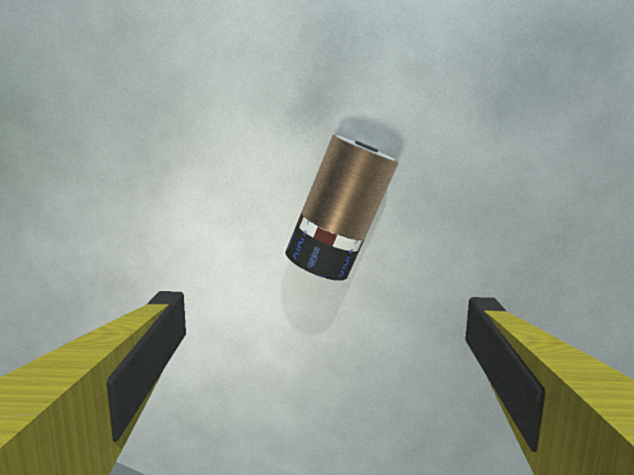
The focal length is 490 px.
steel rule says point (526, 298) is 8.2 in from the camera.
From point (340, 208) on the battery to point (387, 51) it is 2.5 in.
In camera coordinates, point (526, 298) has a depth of 8.2 in.
